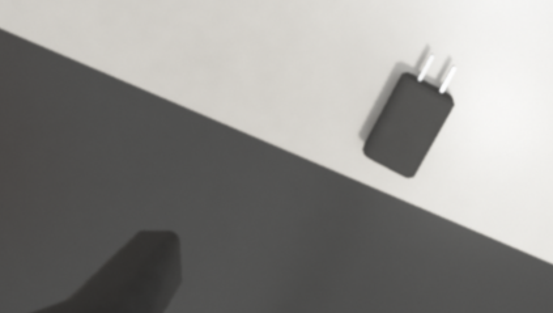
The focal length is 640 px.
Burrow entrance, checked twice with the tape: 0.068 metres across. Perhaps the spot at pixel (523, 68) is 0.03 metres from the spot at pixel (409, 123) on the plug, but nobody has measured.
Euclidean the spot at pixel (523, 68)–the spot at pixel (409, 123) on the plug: 0.068 metres
